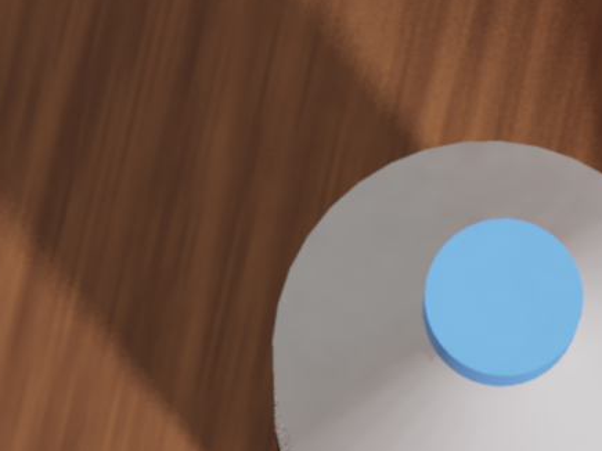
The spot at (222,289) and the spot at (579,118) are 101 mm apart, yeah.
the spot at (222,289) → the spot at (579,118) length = 101 mm
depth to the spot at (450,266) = 988 mm
